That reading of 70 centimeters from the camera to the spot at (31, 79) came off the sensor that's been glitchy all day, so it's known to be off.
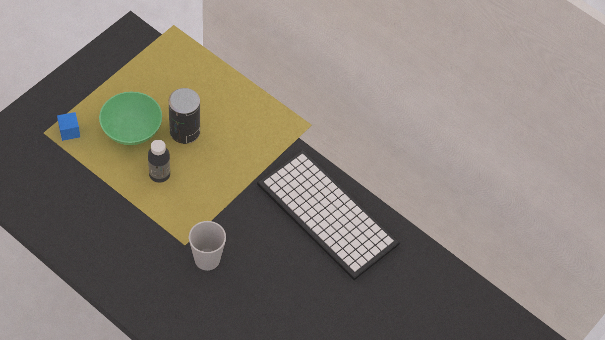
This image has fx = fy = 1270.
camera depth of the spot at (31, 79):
382 centimeters
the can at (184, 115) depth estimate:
266 centimeters
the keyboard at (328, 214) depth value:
266 centimeters
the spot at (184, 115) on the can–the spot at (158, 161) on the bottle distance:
11 centimeters
